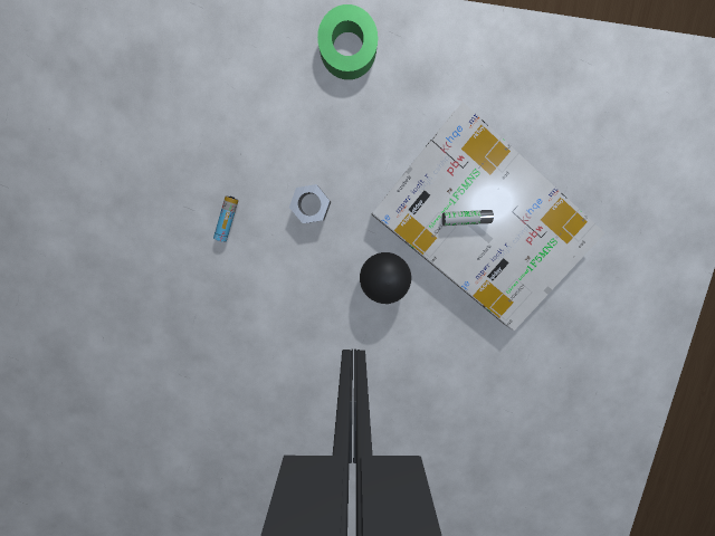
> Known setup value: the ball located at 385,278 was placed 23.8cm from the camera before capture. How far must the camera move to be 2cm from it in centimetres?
21.8cm
